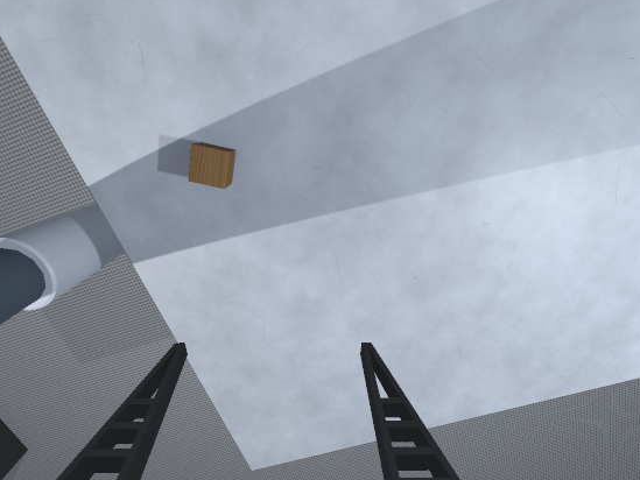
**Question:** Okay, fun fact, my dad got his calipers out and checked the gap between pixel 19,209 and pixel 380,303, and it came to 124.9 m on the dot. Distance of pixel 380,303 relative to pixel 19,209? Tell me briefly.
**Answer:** Roughly 124.9 centimetres. The 124.9 m figure must have the wrong number or unit.

